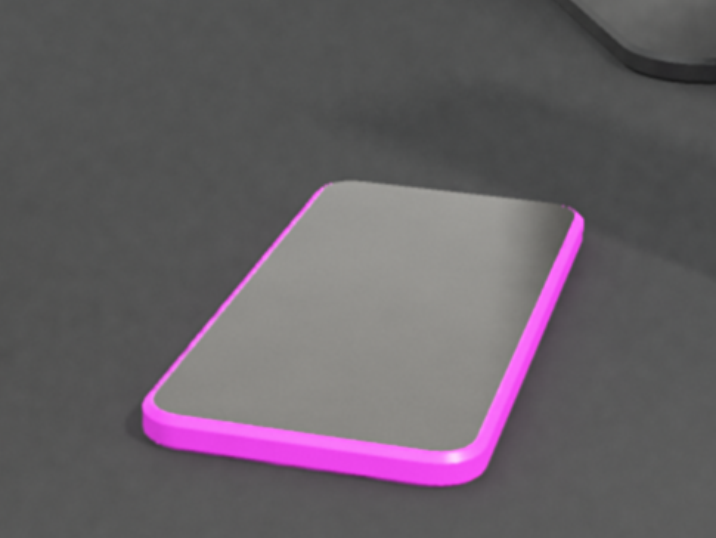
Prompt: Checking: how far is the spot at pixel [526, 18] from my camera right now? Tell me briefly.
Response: Somewhere near 75.5 centimetres.

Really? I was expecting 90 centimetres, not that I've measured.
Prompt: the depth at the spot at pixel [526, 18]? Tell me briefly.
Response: Depth: 75.5 centimetres.

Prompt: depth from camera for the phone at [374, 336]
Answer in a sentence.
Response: That's 45.1 centimetres.

